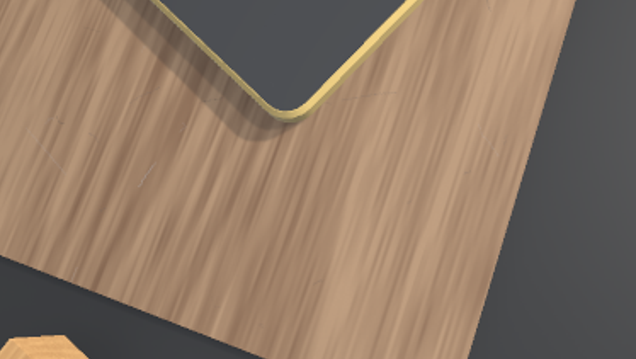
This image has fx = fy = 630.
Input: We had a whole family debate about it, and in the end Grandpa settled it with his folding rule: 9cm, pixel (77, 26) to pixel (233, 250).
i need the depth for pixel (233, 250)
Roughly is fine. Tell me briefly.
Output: The depth is 18cm.
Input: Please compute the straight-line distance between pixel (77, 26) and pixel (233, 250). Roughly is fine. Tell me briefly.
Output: Straight line: 9cm.
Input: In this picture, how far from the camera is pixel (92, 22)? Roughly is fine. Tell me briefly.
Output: 20cm.
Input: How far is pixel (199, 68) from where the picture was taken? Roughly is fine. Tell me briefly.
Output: The camera is 19cm from pixel (199, 68).
